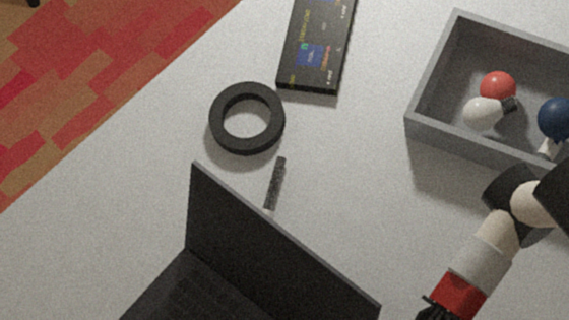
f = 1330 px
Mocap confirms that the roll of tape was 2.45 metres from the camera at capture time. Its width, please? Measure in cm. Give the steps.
Depth = 245.0 cm (from the question)
Opposite edges: (210, 130), (283, 106)
Apparent size = √((283 − 210)² + (130 − 106)²) = 77 px
True size = depth × apparent size / focal length = 245.0 × 77 / 1330 = 14.2 cm
